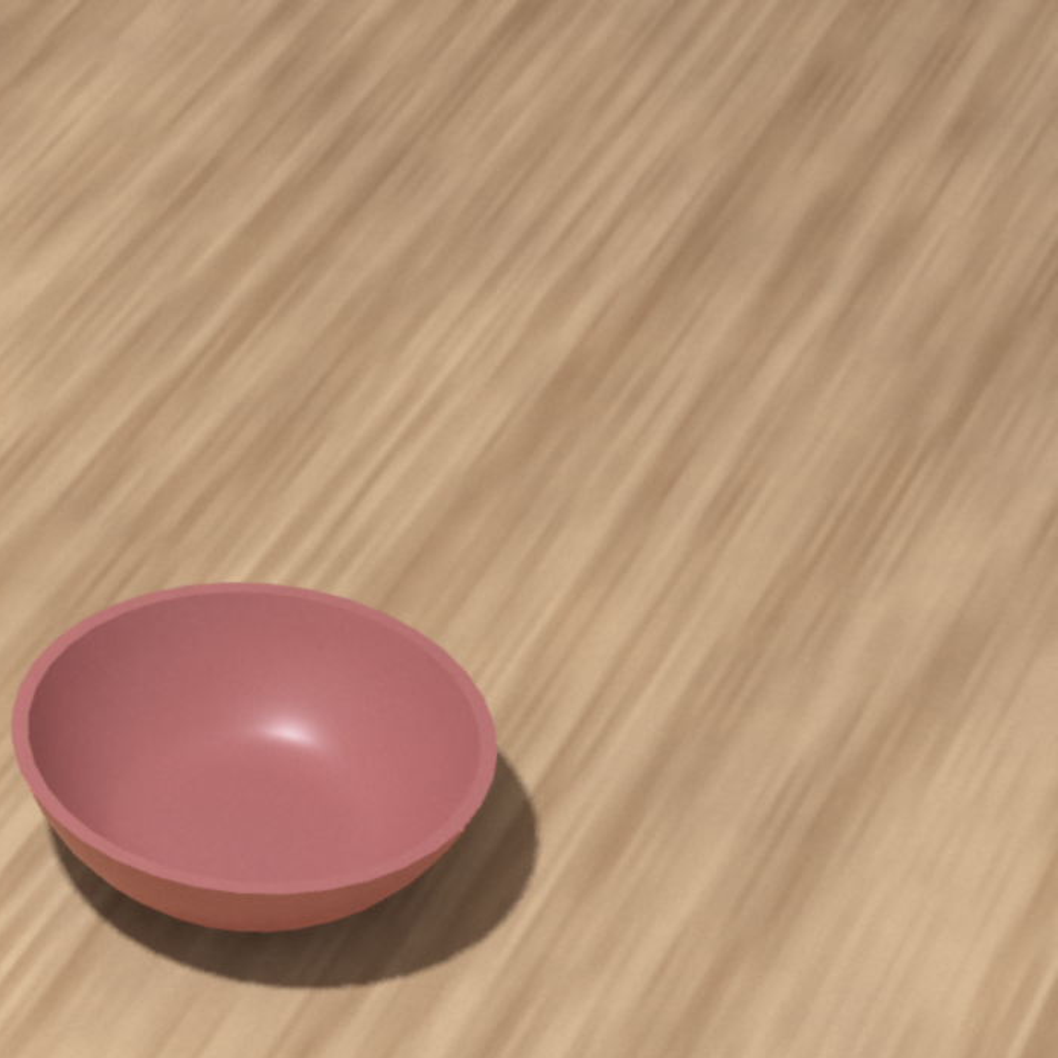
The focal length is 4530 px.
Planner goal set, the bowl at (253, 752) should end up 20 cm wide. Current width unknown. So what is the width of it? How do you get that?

Depth ≈ 80.8 cm
Edge pixels: (16, 756), (496, 756)
Apparent span = 496 - 16 = 480 px
Actual span = depth * apparent span / focal length = 80.8 * 480 / 4530 = 8.6 cm
